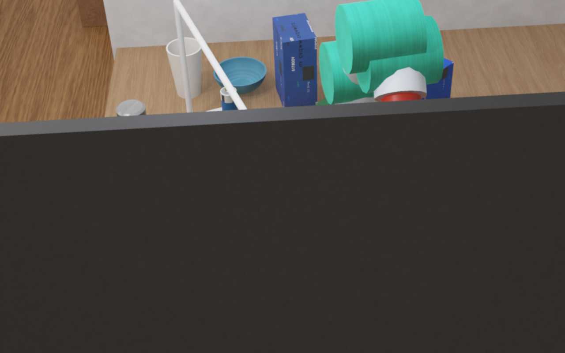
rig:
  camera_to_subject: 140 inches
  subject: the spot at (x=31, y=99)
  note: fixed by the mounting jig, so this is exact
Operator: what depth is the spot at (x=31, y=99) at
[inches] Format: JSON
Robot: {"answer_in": 140}
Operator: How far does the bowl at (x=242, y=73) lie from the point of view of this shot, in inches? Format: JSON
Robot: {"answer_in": 77}
